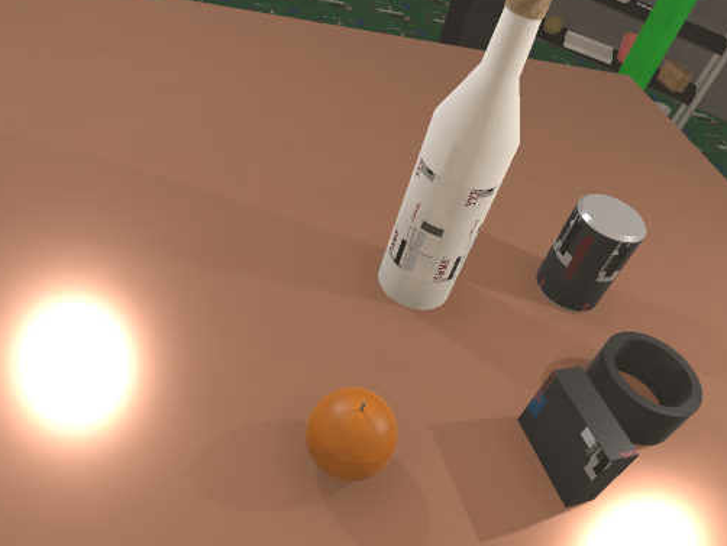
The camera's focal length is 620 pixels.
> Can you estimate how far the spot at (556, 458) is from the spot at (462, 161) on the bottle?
Roughly 25.1 cm.
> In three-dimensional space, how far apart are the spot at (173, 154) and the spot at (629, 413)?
I'd say 53.8 cm.
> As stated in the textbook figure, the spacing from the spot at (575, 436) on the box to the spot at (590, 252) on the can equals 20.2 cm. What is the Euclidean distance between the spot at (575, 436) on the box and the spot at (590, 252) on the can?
According to the information above, 20.2 cm.
